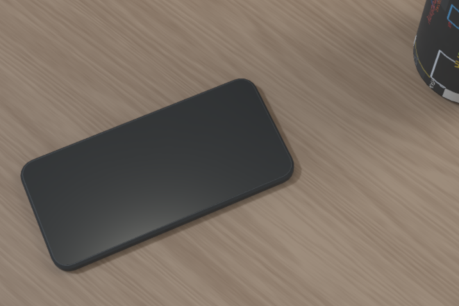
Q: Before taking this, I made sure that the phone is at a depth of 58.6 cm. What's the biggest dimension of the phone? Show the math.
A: Distance from the camera: about 58.6 cm (given)
Edges: (37, 221), (275, 126)
Apparent span = sqrt((275 - 37)^2 + (221 - 126)^2) = 256 px
Focal length: about 960 px
Real span = distance from the camera * apparent span / focal length = 58.6 * 256 / 960 = 15.6 cm
